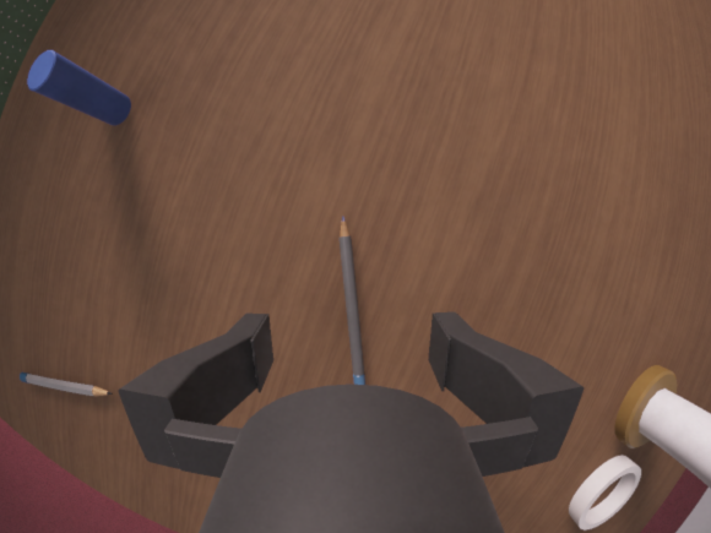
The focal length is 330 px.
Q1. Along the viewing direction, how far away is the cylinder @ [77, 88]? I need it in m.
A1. Roughly 0.119 meters

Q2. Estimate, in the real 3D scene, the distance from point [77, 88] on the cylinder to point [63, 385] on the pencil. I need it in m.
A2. Roughly 0.227 meters

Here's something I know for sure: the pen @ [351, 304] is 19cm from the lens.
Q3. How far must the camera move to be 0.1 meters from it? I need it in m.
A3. 0.09 meters

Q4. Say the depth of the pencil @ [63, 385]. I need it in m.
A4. Roughly 0.181 meters

